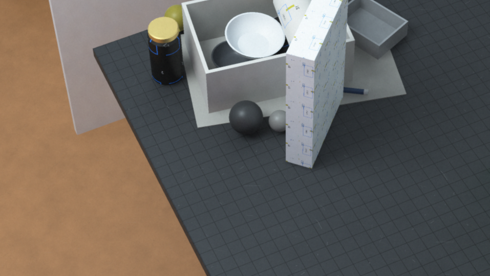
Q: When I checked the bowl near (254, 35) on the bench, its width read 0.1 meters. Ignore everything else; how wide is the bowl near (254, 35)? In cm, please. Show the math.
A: Actual span ≈ 10.0 cm (as stated)
There's nothing to calculate: the width is 10.0 cm.
